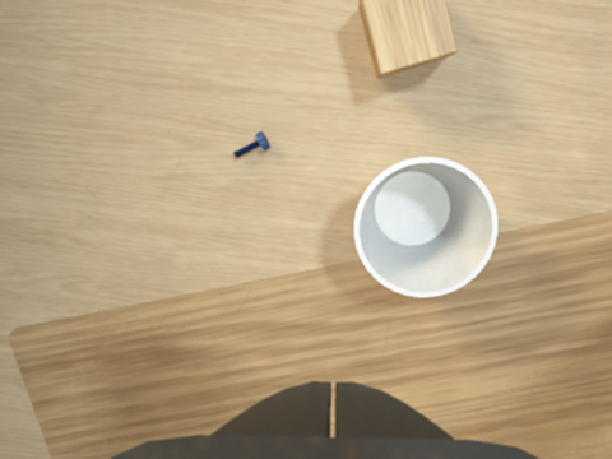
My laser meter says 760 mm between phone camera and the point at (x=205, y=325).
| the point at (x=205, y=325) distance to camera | 760 mm |
